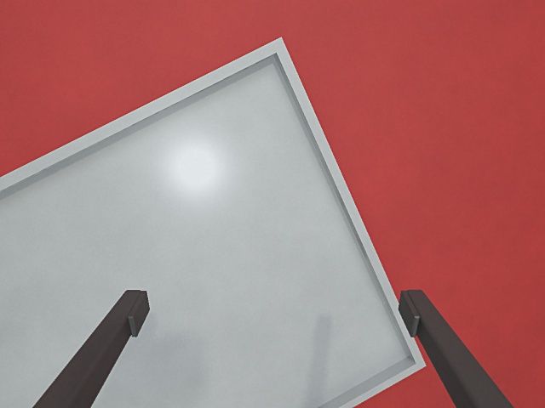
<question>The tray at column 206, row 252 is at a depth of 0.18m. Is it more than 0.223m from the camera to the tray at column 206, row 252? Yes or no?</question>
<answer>No</answer>
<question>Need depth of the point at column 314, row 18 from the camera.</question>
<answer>~0.168m</answer>
